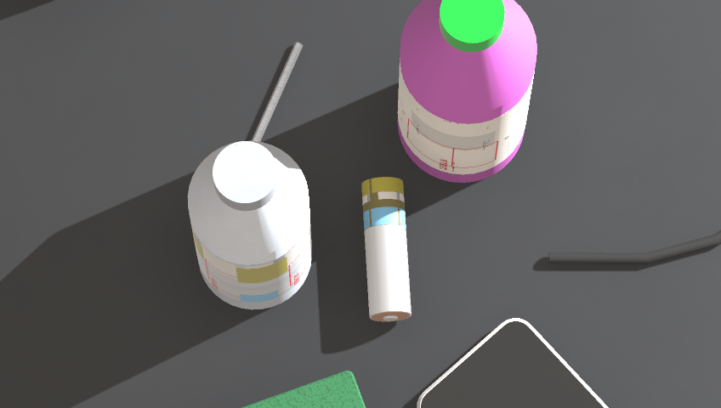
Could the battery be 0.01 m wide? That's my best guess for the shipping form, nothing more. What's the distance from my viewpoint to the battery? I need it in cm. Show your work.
Actual span ≈ 2.0 cm
Endpoints: (366, 250), (406, 247)
Apparent span = sqrt((406 - 366)^2 + (250 - 247)^2) = 40 px
Focal length ≈ 3200 px
Depth = focal length * actual span / apparent span = 3200 * 2.0 / 40 = 160.0 cm
